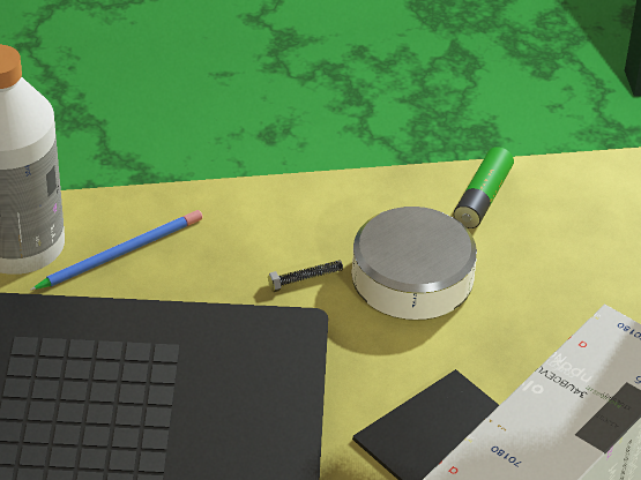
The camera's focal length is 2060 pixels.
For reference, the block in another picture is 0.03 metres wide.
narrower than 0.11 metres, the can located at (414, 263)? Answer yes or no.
Yes.
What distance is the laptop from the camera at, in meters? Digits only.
1.31
